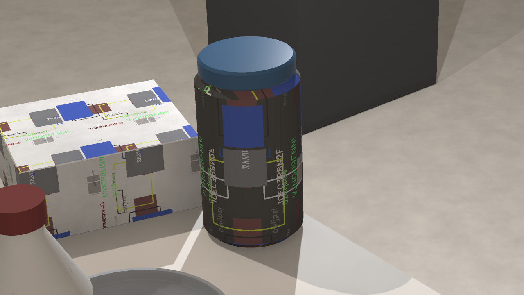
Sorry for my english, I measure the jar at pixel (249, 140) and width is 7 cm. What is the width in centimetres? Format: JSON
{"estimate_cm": 7}
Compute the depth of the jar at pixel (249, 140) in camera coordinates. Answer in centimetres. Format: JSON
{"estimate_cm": 77.3}
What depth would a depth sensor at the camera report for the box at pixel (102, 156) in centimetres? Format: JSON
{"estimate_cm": 82.2}
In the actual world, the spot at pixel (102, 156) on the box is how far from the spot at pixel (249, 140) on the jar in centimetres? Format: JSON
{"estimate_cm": 11.4}
